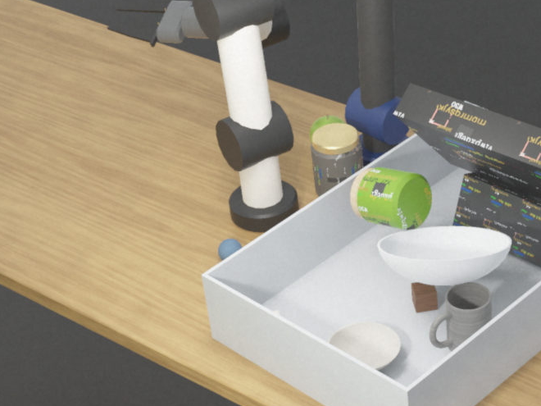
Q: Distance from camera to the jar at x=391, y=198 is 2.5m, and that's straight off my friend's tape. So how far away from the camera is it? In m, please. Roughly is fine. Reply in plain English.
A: The z-distance from the camera to the jar at x=391, y=198 is 2.5m.
